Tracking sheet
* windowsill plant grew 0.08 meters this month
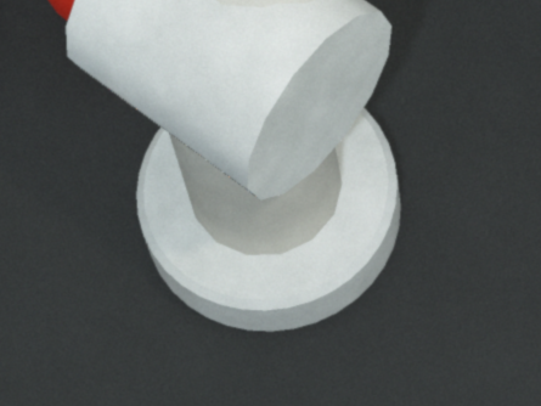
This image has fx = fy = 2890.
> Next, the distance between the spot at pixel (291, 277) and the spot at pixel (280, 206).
0.05 meters
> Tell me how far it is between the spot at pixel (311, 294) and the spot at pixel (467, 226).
0.09 meters
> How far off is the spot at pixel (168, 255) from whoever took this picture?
1.4 meters
